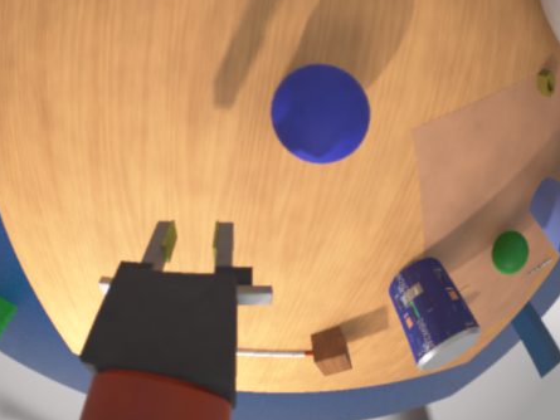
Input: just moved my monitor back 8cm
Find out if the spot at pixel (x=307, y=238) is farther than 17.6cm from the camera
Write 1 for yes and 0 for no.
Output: 1
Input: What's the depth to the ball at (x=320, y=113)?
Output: It's roughly 12.8cm from the lens.
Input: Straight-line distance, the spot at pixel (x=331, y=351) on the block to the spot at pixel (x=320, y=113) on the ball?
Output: Just about 29.9cm.
